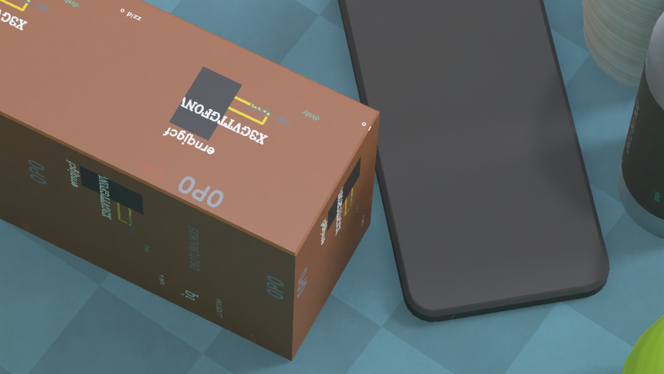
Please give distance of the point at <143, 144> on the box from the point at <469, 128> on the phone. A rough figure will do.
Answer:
About 6 inches
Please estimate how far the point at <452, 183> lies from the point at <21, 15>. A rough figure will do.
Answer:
About 7 inches
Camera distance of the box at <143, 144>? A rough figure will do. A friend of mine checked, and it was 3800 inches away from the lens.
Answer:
I think there's been a mix-up: it looks like 43 inches, not 3800 inches.
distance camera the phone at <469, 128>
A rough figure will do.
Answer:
About 47 inches
